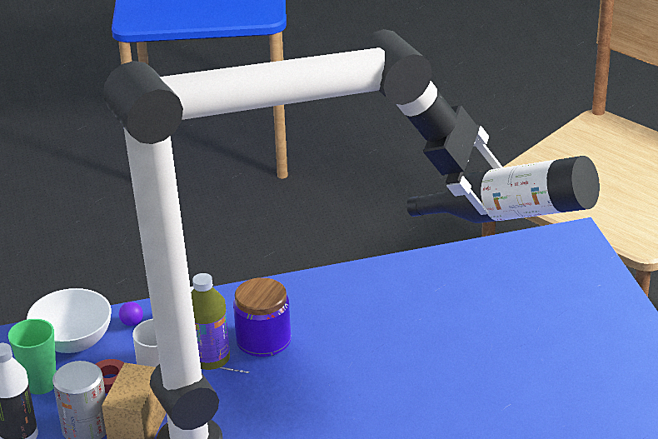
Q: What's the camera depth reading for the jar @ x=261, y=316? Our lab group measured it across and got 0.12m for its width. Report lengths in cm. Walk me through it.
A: Actual size = 12.0 cm (from the question)
Endpoints: (234, 318), (289, 315)
Size in pixels = sqrt((289 - 234)^2 + (318 - 315)^2) = 55 px
Focal length: about 1550 px
Depth = focal length * actual size / size in pixels = 1550 * 12.0 / 55 = 338.2 cm
